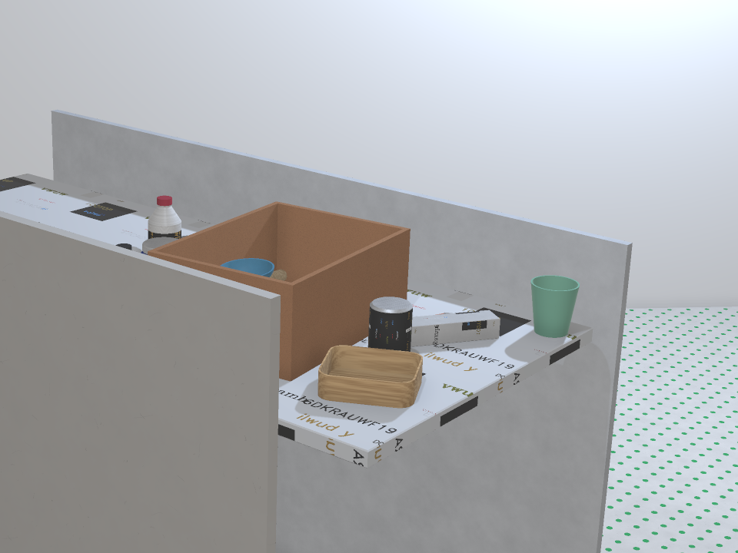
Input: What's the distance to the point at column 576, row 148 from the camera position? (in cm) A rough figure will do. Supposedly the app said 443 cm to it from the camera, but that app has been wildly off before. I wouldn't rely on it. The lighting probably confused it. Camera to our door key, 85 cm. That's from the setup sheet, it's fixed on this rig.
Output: 503
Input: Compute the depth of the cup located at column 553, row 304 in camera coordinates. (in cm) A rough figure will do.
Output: 258
